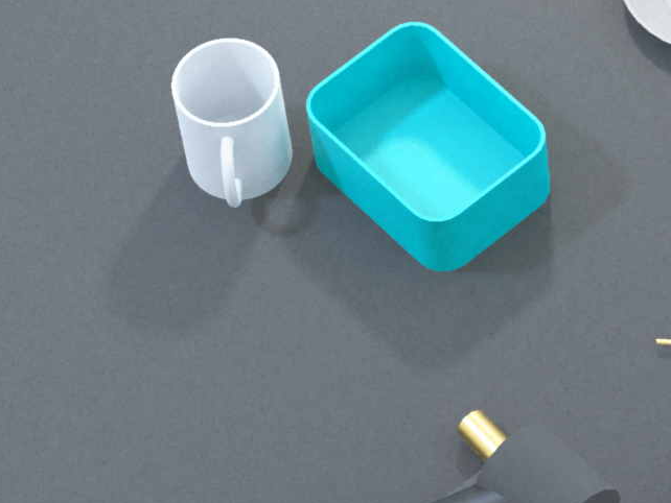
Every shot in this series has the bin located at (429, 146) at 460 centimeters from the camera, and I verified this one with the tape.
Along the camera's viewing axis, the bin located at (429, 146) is 460 centimeters out.
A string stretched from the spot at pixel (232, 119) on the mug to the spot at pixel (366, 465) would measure 44 centimeters.
